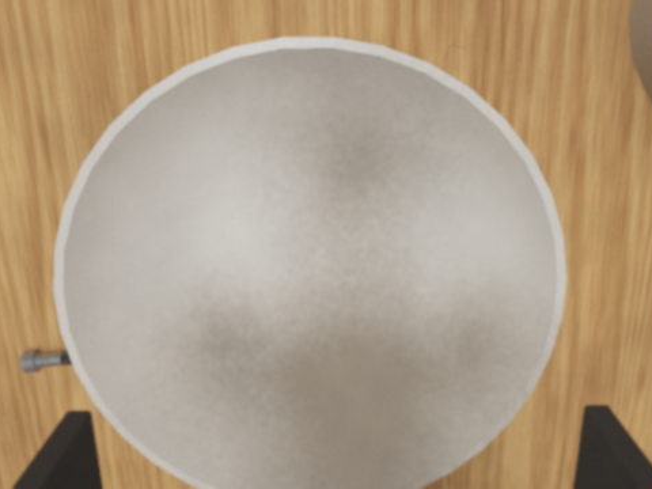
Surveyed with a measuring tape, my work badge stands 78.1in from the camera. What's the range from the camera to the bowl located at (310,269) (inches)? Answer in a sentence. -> The distance from the camera to the bowl located at (310,269) is 9.6in.
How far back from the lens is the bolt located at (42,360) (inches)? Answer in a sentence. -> The z-distance from the camera to the bolt located at (42,360) is 9.9in.
